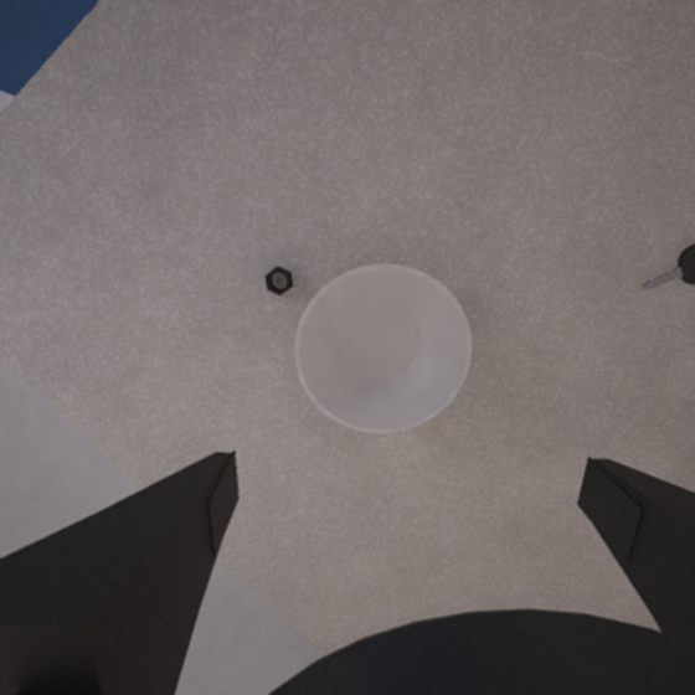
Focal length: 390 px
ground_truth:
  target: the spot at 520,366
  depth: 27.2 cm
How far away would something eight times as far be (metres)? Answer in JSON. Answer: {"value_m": 2.176}
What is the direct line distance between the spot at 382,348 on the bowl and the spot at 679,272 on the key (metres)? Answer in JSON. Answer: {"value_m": 0.197}
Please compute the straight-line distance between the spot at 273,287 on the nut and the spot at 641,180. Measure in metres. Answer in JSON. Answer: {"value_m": 0.237}
